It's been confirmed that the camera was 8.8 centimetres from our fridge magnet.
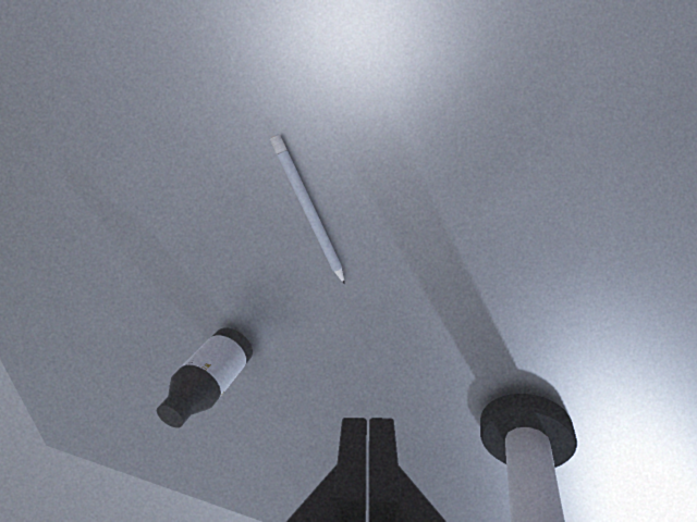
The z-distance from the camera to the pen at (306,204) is 33.8 centimetres.
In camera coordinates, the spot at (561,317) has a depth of 32.1 centimetres.
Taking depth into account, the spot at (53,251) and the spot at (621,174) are 61 centimetres apart.
